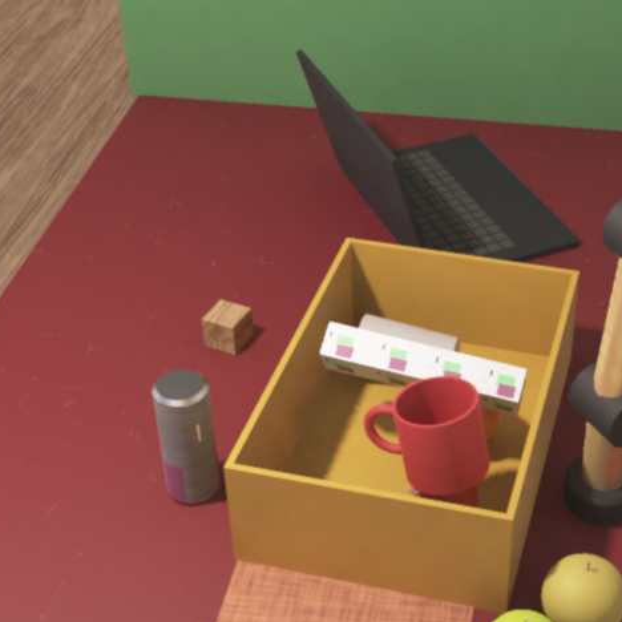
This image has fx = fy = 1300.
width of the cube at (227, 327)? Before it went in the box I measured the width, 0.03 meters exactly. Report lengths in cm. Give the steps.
Real size = 3.0 cm (from the question)
Answer: 3.0 cm
